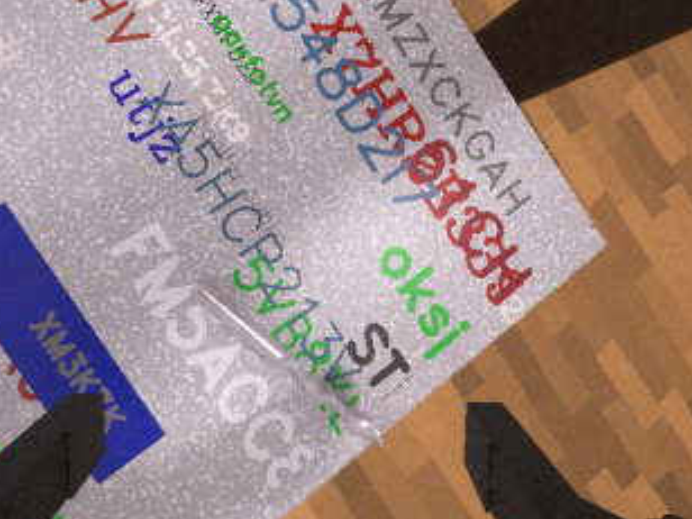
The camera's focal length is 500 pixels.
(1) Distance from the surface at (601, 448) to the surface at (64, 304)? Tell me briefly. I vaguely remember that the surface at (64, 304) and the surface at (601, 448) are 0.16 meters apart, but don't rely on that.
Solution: A string stretched from the surface at (64, 304) to the surface at (601, 448) would measure 1.145 meters.
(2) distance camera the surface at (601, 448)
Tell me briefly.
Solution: In camera coordinates, the surface at (601, 448) has a depth of 1.086 meters.
